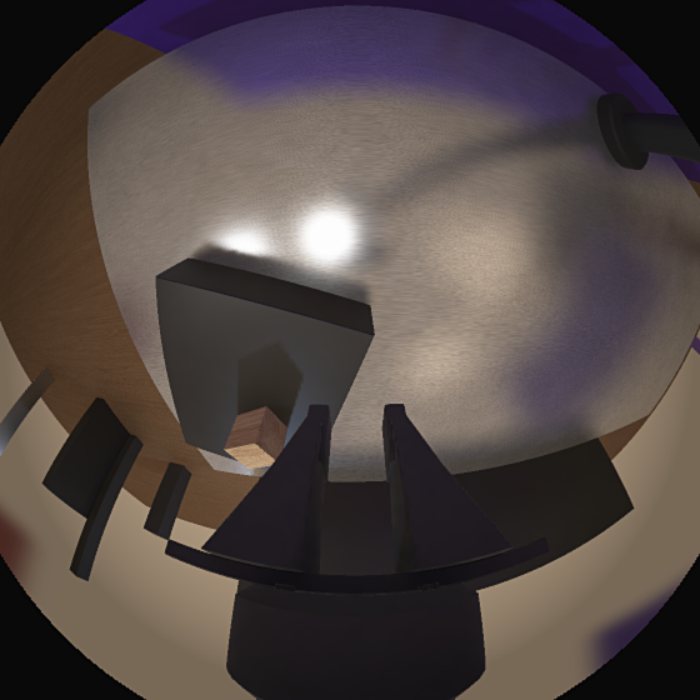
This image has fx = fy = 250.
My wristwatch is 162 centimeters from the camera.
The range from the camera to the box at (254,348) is 18 centimeters.
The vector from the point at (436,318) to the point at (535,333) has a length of 13 centimeters.
